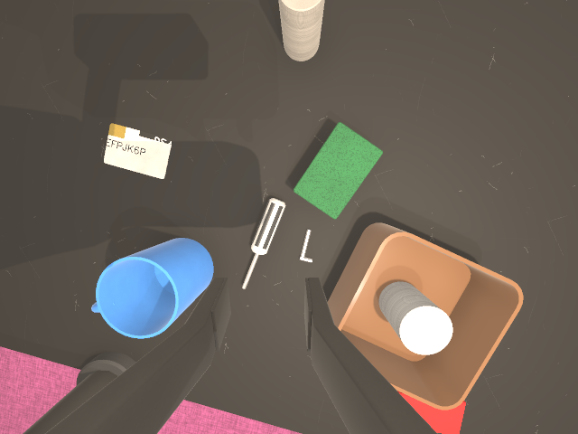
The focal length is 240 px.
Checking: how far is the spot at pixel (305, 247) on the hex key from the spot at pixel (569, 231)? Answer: 33.7 cm
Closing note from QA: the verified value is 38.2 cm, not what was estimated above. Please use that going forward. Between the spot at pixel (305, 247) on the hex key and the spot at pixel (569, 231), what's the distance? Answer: 38.2 cm
